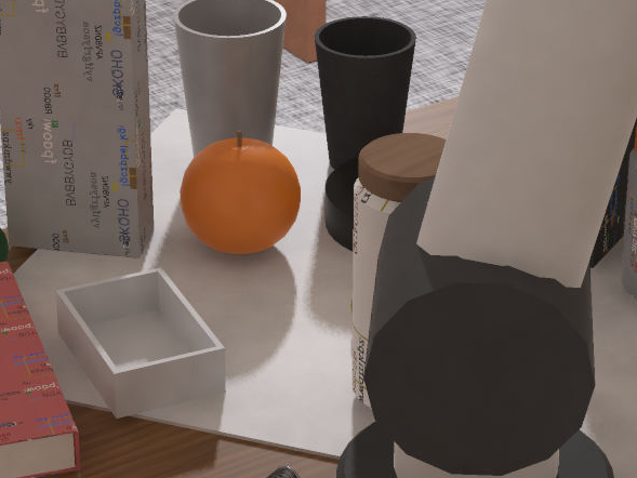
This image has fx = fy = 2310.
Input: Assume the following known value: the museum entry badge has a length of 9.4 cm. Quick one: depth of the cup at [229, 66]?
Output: 146.2 cm
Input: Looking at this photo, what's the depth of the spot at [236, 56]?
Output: 145.9 cm
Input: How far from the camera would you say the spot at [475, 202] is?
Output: 105.1 cm
